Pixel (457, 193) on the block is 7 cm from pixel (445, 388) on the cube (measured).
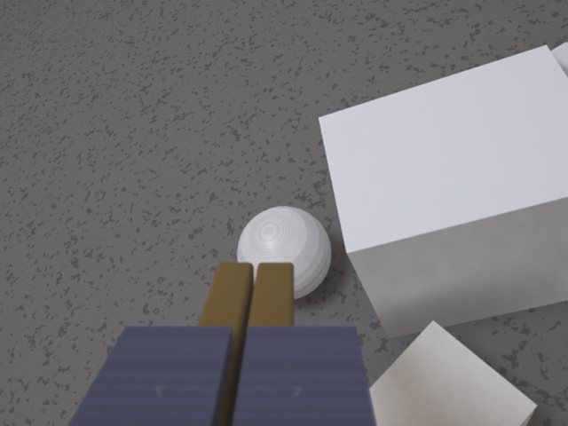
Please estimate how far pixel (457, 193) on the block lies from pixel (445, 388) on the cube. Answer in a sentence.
The 3D distance between pixel (457, 193) on the block and pixel (445, 388) on the cube comes to 7 cm.
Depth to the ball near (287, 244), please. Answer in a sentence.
The ball near (287, 244) is at a depth of 22 cm.
